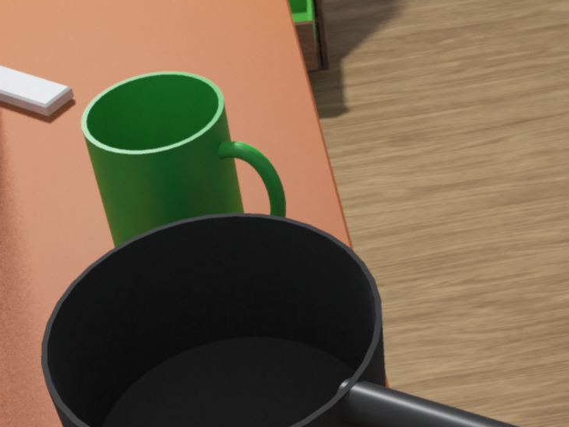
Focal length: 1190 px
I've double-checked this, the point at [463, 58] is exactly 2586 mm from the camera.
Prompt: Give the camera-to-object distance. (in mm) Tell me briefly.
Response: Using the given value, 2586 mm.

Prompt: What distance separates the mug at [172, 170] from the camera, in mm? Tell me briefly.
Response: Depth: 685 mm.

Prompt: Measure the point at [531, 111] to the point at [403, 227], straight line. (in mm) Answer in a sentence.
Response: It comes to 433 mm.

